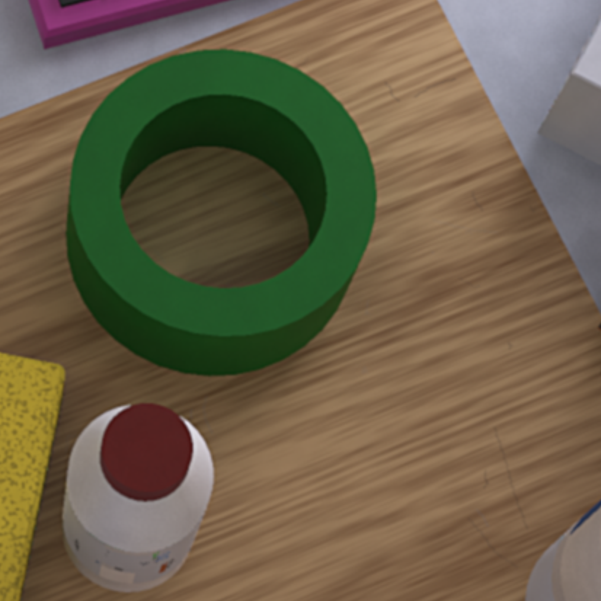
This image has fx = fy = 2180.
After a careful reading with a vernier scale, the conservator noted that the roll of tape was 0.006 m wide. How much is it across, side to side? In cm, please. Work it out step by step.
0.006 m can't be right, so I'll go by the picture.
Distance ≈ 79.4 cm
Edges: (68, 196), (372, 230)
Apparent size = √((372 - 68)² + (230 - 196)²) = 306 px
Actual size = distance · apparent size / focal length = 79.4 · 306 / 2180 = 11.1 cm
